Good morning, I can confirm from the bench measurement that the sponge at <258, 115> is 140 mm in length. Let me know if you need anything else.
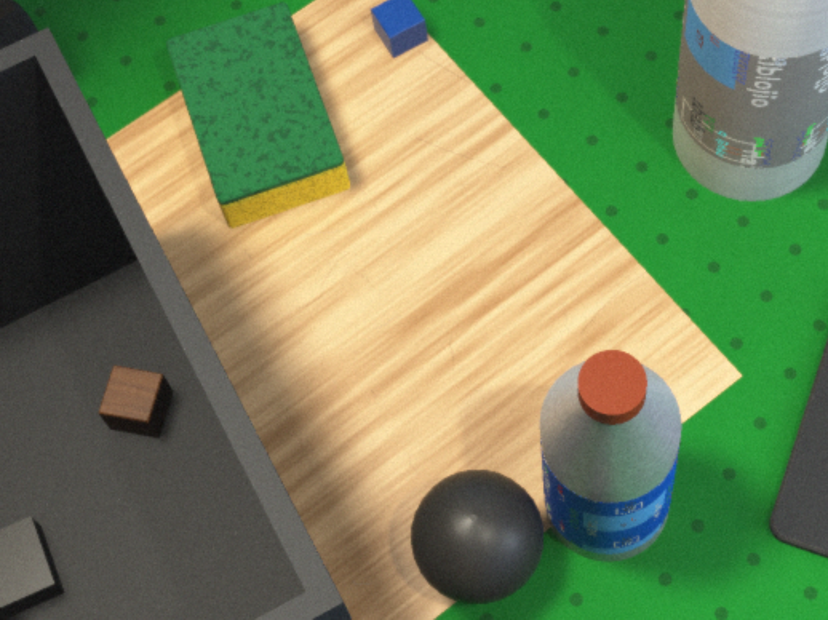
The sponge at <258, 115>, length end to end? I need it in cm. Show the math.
Physical size ≈ 14.0 cm (given)
So the length is 14.0 cm.
